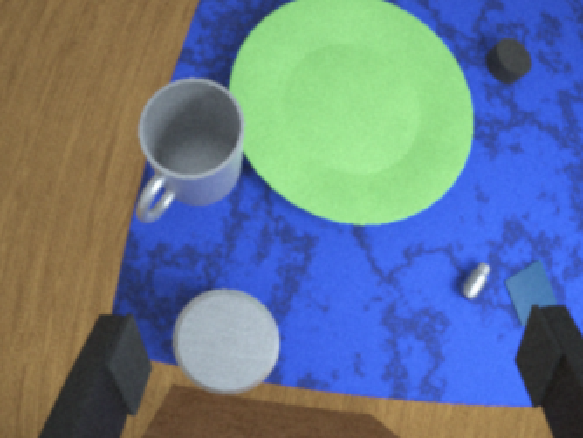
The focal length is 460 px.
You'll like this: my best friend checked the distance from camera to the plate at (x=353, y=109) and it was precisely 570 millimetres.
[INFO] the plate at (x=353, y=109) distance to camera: 570 millimetres.
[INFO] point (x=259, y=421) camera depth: 1306 millimetres.
